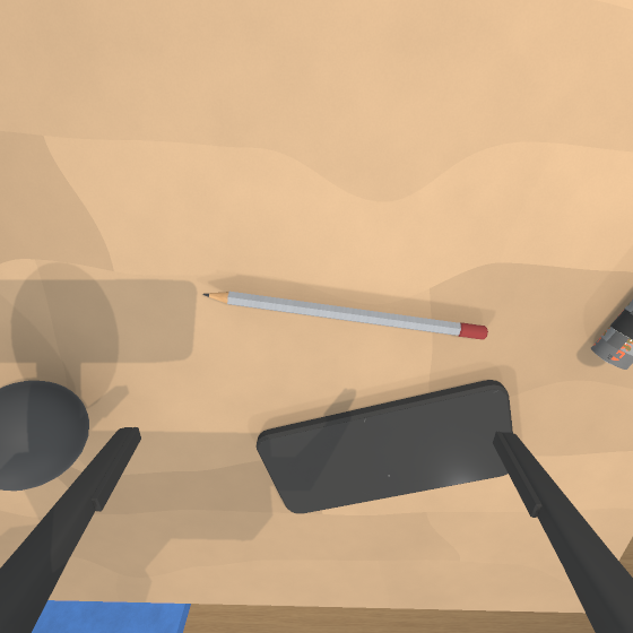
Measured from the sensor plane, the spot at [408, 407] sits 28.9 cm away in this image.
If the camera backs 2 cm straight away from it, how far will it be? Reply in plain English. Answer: That comes to 30.9 cm.
